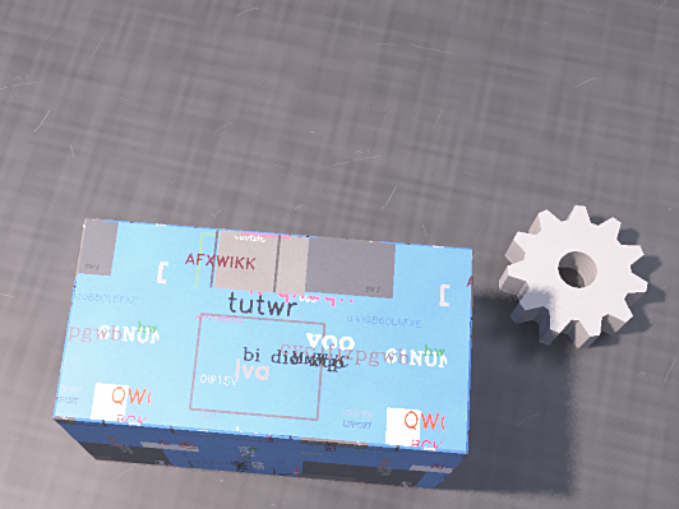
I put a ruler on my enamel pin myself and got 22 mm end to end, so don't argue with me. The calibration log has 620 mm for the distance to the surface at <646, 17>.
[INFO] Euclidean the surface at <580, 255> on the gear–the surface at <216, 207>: 191 mm
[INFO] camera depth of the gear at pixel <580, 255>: 547 mm
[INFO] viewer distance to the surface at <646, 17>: 620 mm
